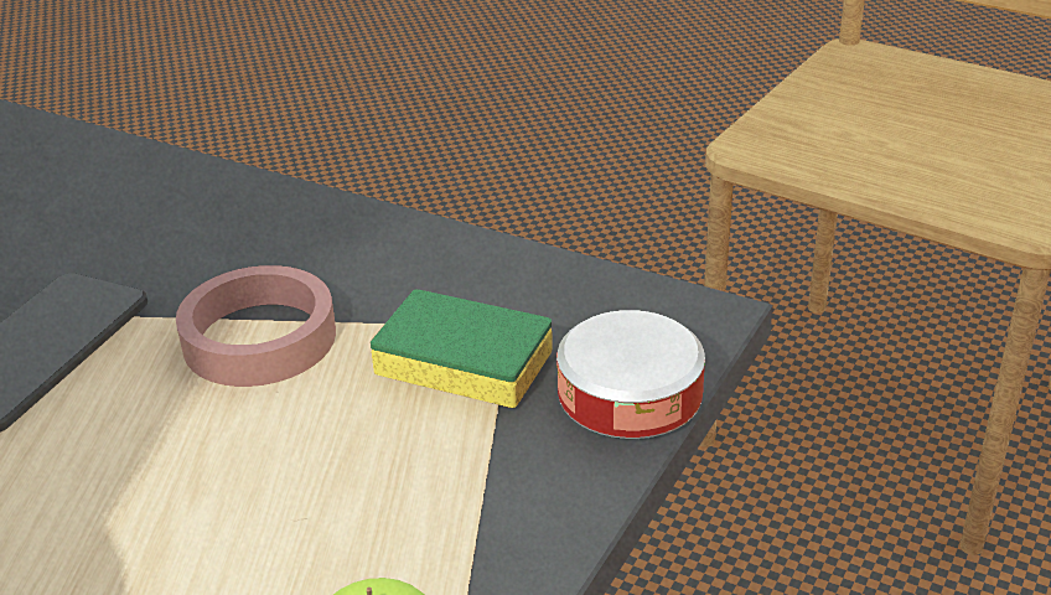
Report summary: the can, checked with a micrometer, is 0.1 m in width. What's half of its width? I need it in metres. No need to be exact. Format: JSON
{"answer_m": 0.05}

